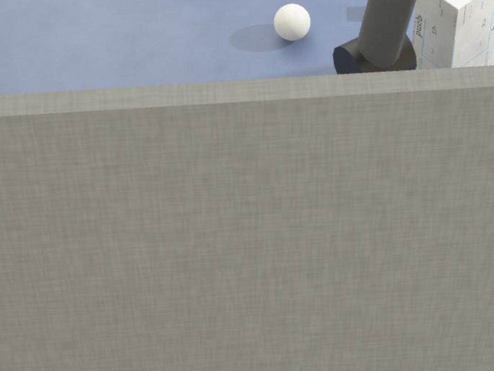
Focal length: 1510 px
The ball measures 4 cm across.
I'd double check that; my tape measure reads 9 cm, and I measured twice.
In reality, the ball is 9 cm wide.
